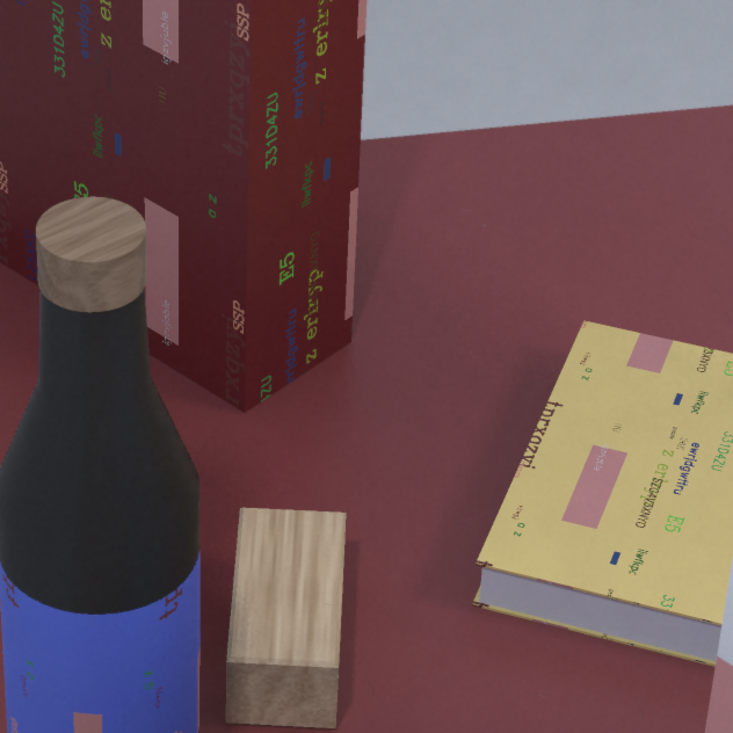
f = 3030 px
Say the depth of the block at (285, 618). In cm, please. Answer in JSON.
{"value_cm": 99.5}
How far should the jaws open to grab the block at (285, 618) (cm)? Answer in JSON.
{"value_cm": 3.6}
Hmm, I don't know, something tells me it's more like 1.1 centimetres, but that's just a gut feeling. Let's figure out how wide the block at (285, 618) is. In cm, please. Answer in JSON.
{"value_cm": 3.6}
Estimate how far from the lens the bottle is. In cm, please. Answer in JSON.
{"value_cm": 86.4}
